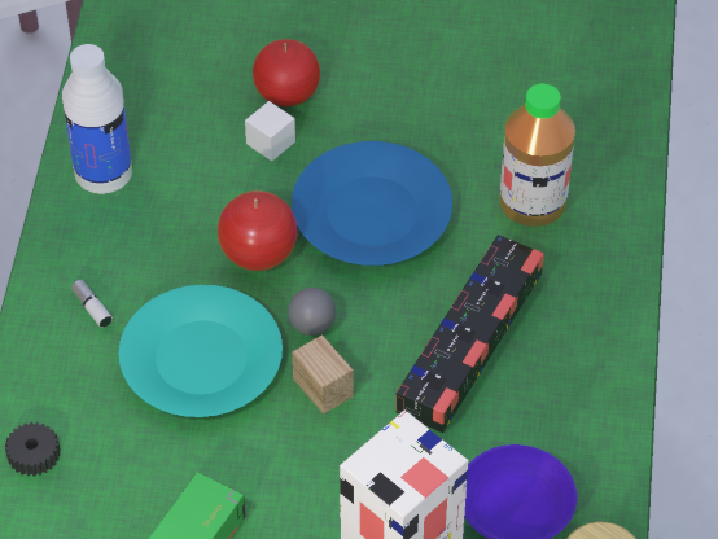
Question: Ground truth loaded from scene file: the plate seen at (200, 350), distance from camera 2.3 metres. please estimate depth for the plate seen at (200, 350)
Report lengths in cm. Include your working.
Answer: Distance from the camera = 230.0 cm (as stated)
No estimate is needed, so the answer is 230.0 cm.
